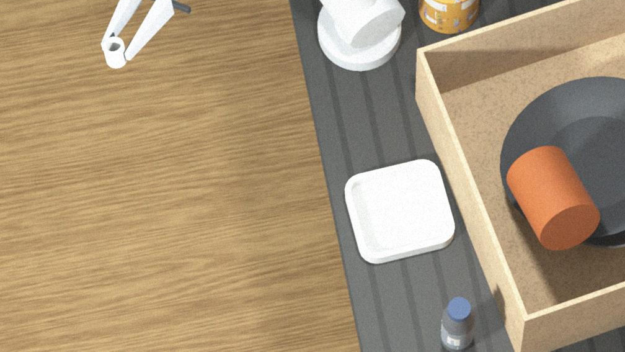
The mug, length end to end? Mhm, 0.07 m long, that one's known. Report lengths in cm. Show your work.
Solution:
Real size = 7.0 cm (from the question)
No estimate is needed, so the answer is 7.0 cm.
